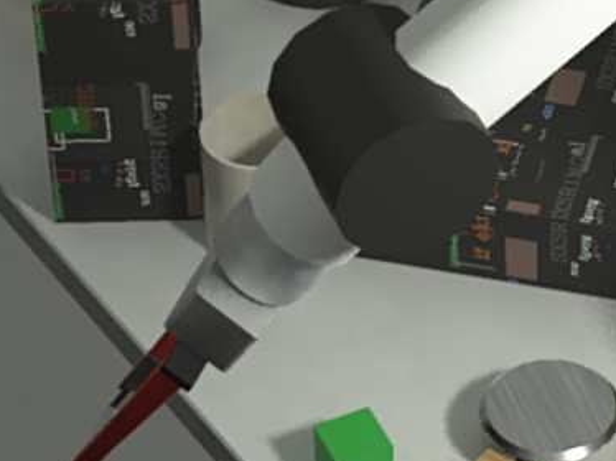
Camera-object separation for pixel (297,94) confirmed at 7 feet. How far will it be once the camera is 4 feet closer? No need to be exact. It works out to 3 feet.
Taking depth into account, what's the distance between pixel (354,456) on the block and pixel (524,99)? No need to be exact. 1 foot
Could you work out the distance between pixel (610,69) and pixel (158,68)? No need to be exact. I get 1 foot.
